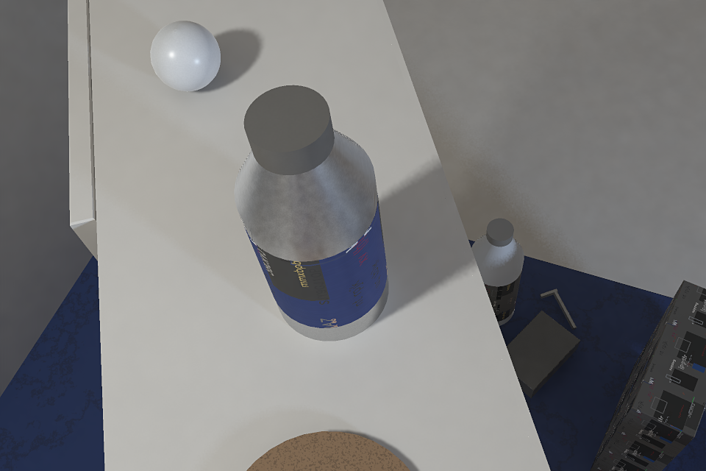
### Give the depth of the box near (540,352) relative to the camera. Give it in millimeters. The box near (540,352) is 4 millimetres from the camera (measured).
Roughly 924 millimetres. The 4 millimetres figure must have the wrong number or unit.

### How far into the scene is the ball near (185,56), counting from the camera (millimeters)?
approximately 412 millimetres

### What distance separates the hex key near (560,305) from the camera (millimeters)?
approximately 980 millimetres

